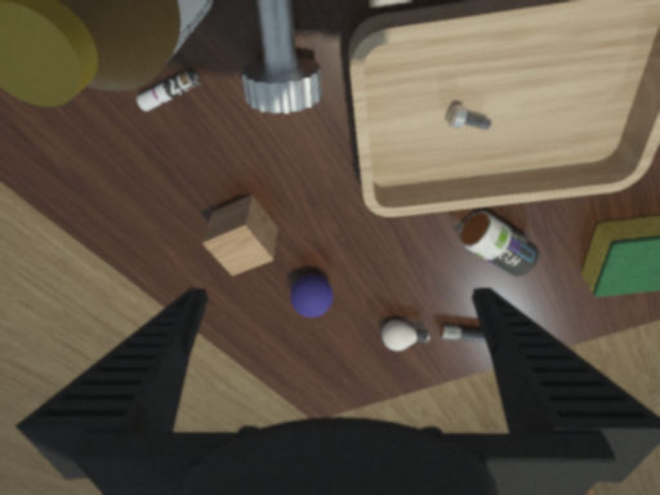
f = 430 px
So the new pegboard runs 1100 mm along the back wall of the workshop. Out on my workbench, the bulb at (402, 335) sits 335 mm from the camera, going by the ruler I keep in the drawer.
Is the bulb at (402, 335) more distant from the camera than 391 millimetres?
No
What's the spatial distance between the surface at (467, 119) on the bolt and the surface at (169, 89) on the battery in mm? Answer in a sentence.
The distance from the surface at (467, 119) on the bolt to the surface at (169, 89) on the battery is 153 millimetres.
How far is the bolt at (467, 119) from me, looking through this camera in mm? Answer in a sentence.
Along the camera's viewing axis, the bolt at (467, 119) is 225 millimetres out.
